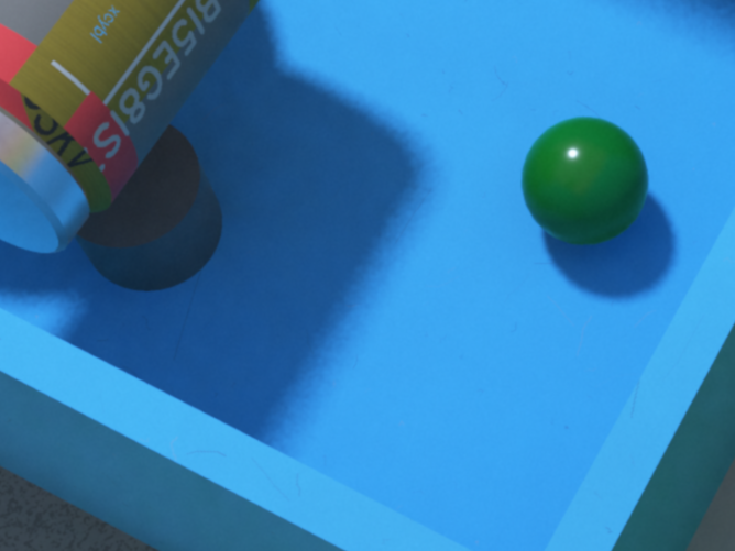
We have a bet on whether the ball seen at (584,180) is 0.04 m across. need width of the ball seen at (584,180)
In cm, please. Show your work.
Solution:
Depth ≈ 57.9 cm
Opposite edges: (522, 180), (647, 180)
Size in pixels = 647 - 522 = 125 px
Focal length ≈ 1760 px
Physical size = depth * size in pixels / focal length = 57.9 * 125 / 1760 = 4.1 cm
